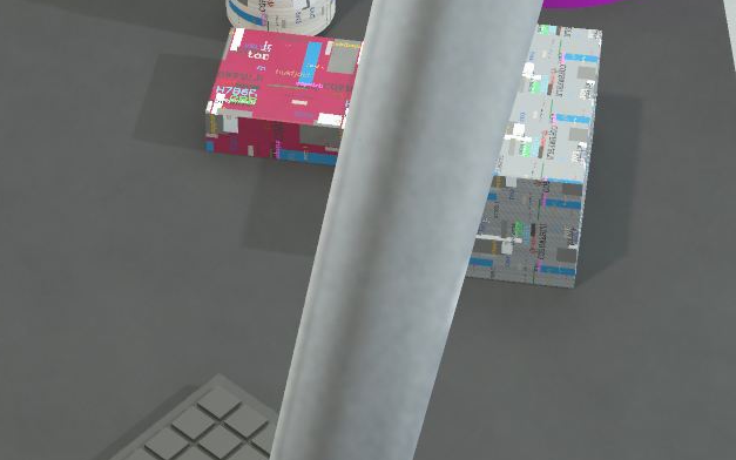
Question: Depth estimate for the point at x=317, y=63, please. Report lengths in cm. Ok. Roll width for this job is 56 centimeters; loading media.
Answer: around 153.2 centimeters

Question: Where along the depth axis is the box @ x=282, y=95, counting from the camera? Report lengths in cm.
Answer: around 151.3 centimeters

